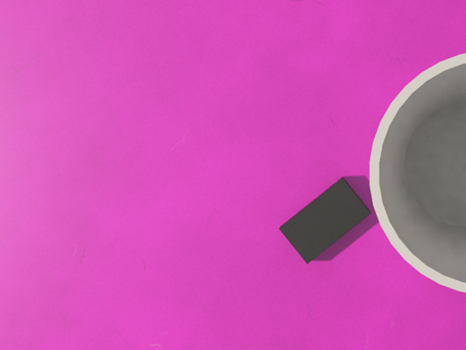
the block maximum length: 3.1 cm.
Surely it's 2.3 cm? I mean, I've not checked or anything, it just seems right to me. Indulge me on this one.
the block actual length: 3.1 cm.
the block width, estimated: 1.7 cm.
